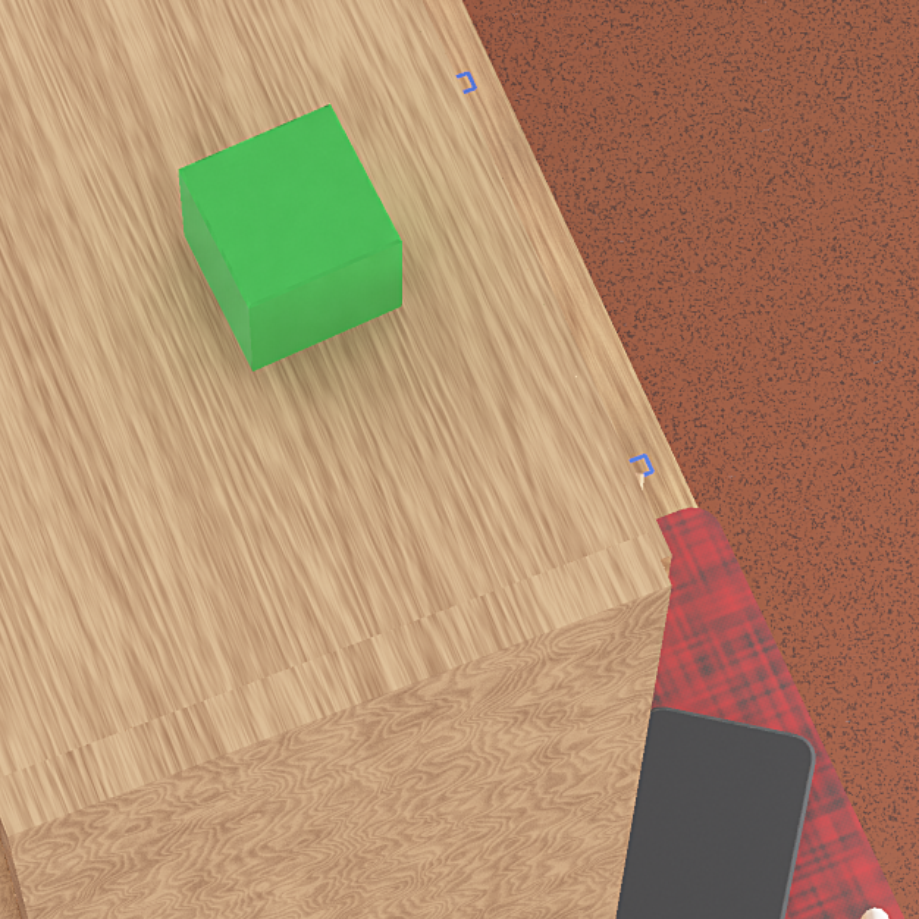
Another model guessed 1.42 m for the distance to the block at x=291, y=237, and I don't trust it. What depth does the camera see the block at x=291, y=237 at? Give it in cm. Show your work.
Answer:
True size ≈ 5.4 cm
Edges: (204, 275), (379, 198)
Apparent size = √((379 − 204)² + (275 − 198)²) = 191 px
Focal length ≈ 4770 px
Depth = focal length × true size ÷ apparent size = 4770 × 5.4 ÷ 191 = 134.9 cm
